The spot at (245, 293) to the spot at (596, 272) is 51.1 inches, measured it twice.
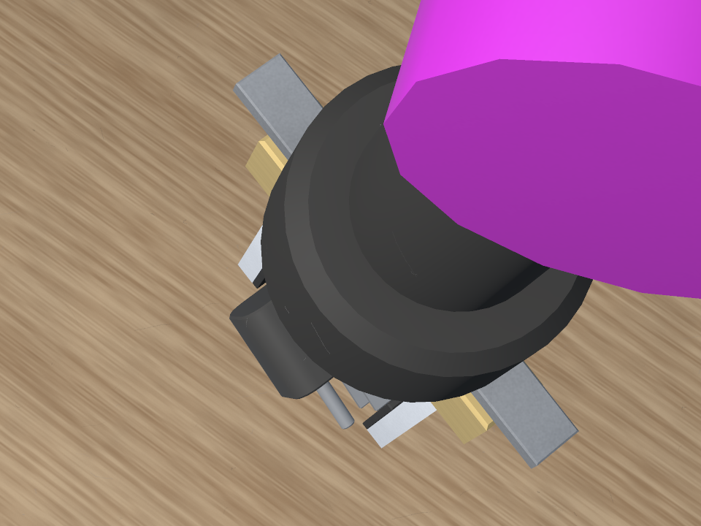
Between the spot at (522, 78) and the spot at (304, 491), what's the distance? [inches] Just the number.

51.5

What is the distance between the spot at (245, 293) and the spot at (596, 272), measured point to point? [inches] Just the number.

51.1

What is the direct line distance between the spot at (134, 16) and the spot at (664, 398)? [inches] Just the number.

22.1

